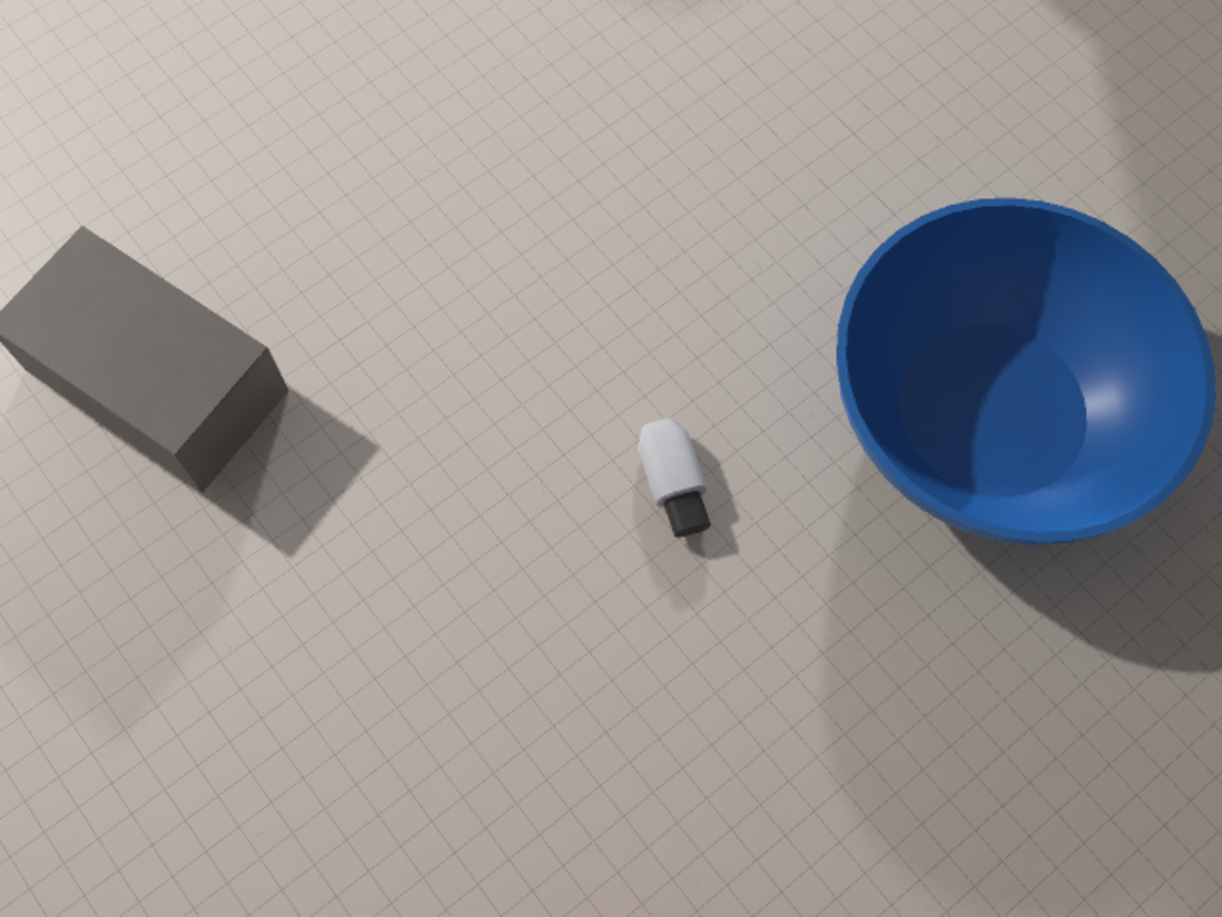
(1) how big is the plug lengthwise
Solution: 0.039 meters
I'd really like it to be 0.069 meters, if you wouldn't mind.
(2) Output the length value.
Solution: 0.039 meters
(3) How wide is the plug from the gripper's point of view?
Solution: 0.017 meters
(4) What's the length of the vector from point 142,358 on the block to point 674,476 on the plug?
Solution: 0.173 meters
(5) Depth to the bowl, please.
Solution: 0.474 meters
